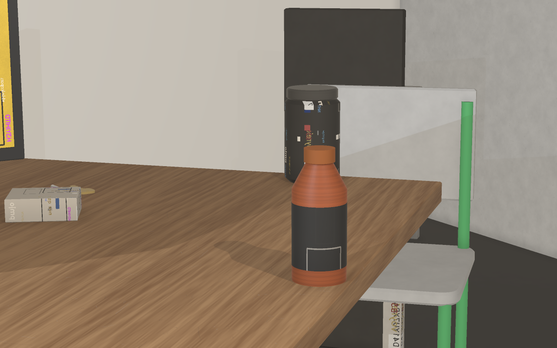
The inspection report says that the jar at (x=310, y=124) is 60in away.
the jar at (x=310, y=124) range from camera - 60in
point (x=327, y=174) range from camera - 41.8in
